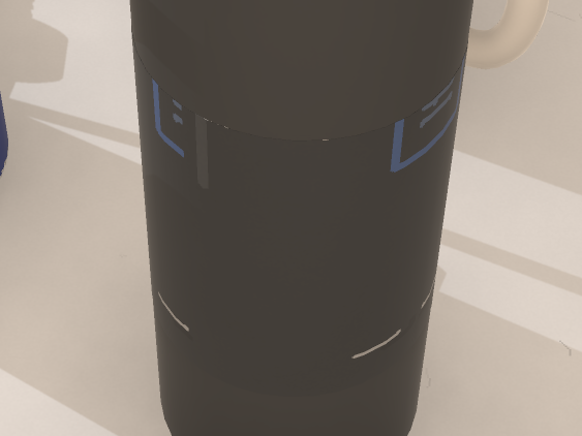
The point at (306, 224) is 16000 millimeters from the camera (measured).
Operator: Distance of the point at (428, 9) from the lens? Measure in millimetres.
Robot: 257 millimeters
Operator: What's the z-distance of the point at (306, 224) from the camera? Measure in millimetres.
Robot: 16000 millimeters can't be right. It looks like about 286 millimeters.
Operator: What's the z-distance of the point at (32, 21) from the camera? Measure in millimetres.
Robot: 456 millimeters
